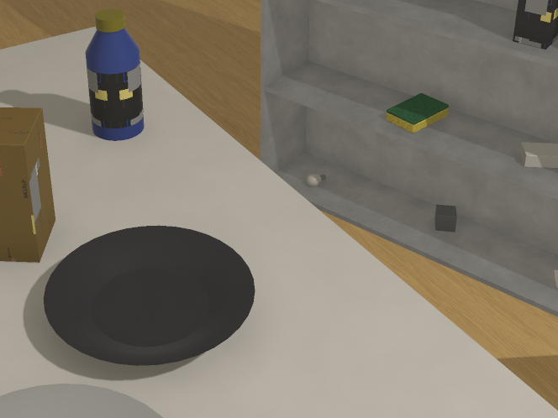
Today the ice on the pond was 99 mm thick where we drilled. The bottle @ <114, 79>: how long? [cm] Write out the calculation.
Depth ≈ 95.3 cm
Opposite edges: (109, 9), (118, 140)
Size in pixels = √((118 - 109)² + (140 - 9)²) = 131 px
Focal length ≈ 920 px
True size = depth · size in pixels / focal length = 95.3 · 131 / 920 = 13.6 cm
